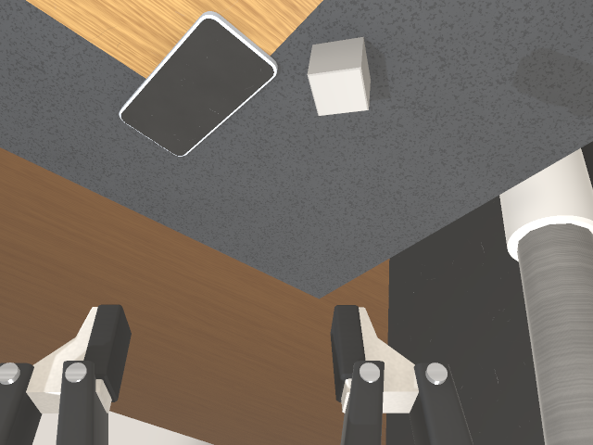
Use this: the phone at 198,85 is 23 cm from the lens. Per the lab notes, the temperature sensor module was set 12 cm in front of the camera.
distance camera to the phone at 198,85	23 cm.
